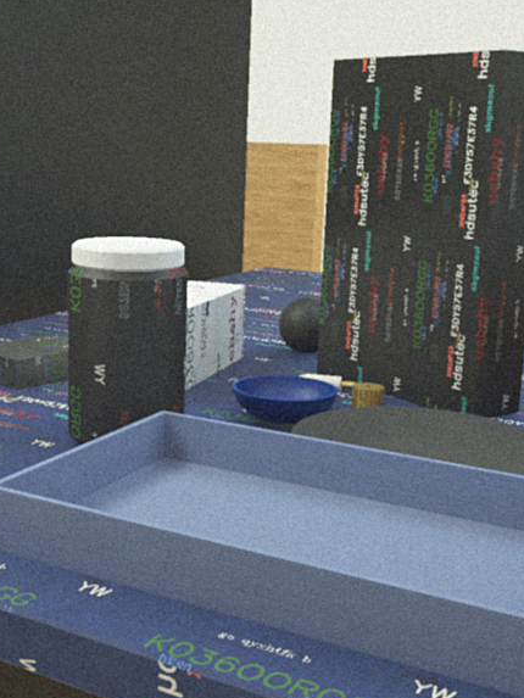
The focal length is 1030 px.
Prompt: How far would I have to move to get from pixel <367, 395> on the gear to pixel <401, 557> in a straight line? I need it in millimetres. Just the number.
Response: 287

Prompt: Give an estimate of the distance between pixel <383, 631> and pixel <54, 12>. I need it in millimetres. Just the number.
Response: 986

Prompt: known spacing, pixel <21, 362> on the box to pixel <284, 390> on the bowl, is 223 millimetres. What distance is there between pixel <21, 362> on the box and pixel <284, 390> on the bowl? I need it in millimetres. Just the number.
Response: 223

